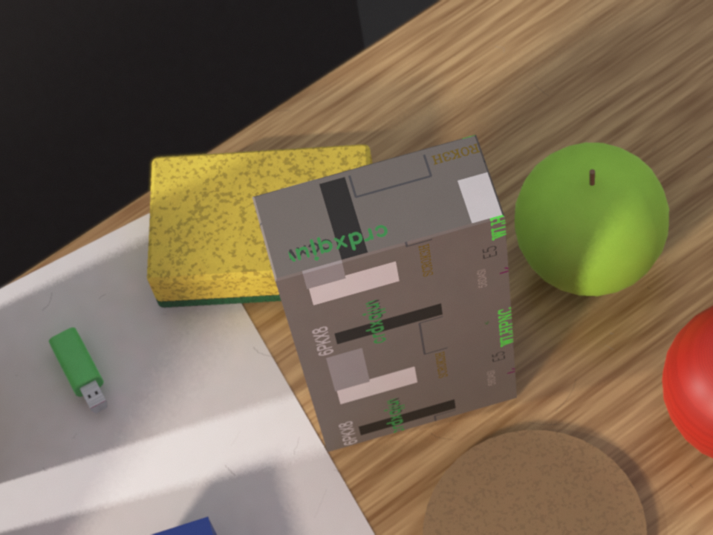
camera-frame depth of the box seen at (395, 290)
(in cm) Roughly 72.6 cm.
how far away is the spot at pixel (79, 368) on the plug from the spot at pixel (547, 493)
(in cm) The distance is about 22.1 cm.
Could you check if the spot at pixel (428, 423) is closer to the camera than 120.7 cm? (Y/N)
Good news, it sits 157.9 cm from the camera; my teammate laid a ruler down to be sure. N
